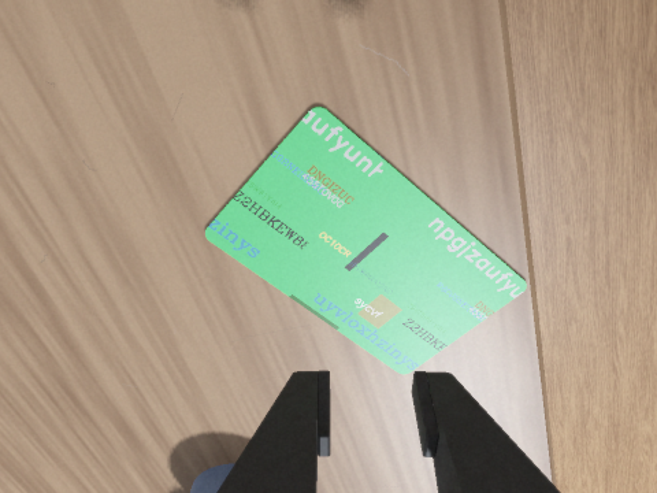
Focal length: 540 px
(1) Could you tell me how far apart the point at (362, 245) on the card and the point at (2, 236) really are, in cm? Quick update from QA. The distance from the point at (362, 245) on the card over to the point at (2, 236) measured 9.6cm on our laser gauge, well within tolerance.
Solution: 9.6cm
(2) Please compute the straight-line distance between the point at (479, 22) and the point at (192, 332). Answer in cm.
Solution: 11.1cm
